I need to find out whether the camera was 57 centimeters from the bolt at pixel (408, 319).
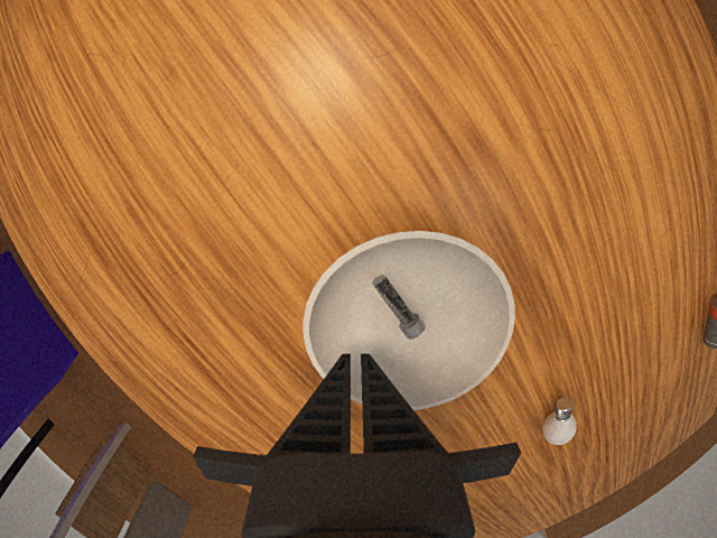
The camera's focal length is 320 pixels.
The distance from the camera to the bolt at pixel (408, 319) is 16.3 centimeters.
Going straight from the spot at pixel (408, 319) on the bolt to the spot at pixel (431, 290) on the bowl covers 2 centimeters.
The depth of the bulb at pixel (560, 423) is 18.8 centimeters.
